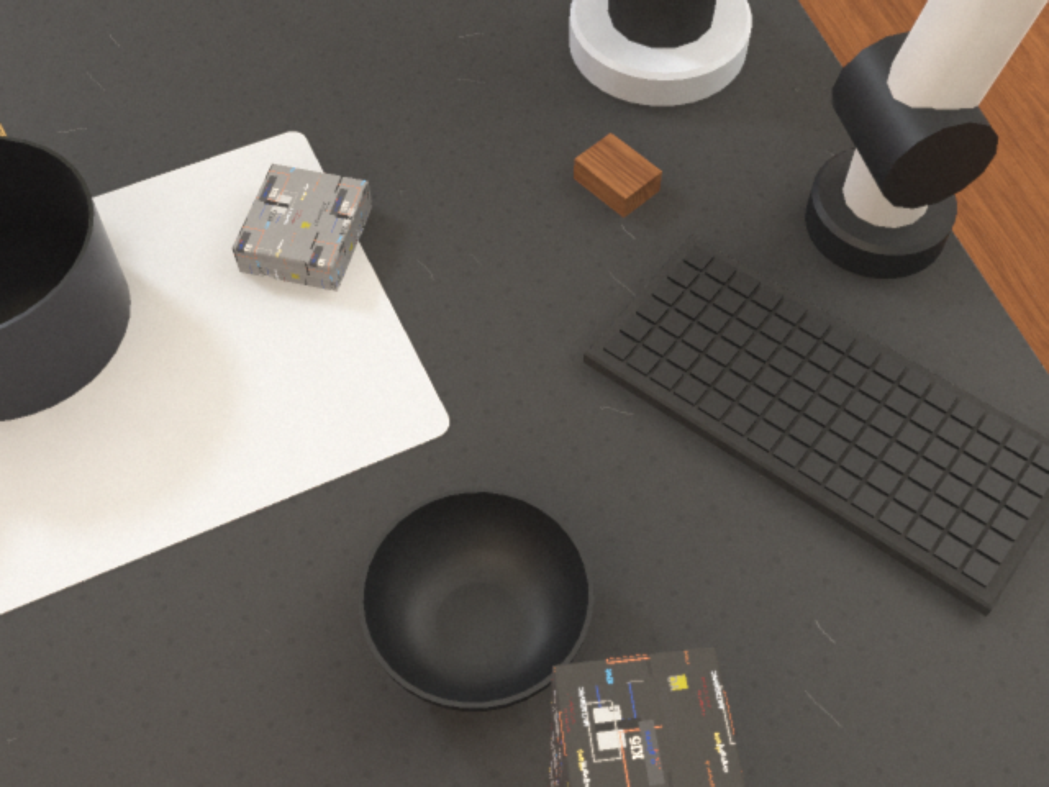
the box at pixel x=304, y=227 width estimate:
78 millimetres
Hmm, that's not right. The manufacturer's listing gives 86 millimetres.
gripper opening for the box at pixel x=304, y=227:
86 millimetres
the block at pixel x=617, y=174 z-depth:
1000 millimetres
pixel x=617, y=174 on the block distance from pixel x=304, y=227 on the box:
253 millimetres
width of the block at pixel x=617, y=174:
63 millimetres
